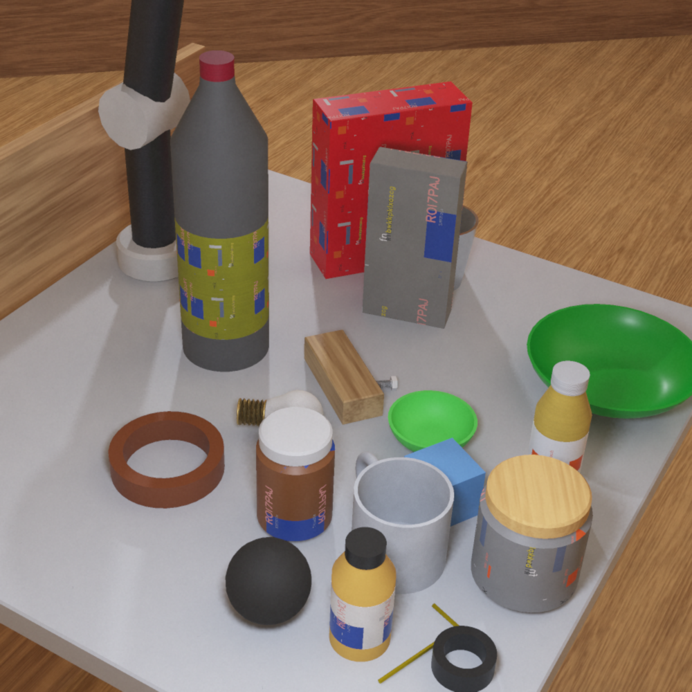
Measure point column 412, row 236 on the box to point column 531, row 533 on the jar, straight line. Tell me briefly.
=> Estimated: 397 millimetres.
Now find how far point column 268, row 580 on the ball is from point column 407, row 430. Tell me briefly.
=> Looks like 268 millimetres.
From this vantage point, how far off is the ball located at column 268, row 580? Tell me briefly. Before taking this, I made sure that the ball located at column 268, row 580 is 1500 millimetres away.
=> From what you told me, 1500 millimetres.
